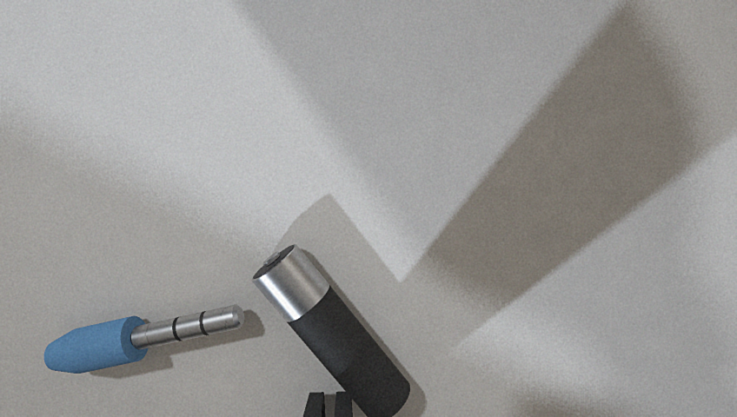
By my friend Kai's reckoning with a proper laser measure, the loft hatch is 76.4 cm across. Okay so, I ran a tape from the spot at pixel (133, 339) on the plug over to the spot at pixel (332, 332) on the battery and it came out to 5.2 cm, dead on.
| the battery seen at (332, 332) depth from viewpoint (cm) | 10.6 |
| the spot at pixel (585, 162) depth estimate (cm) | 10.8 |
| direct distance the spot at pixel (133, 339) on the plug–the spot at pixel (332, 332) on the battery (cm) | 5.2 |
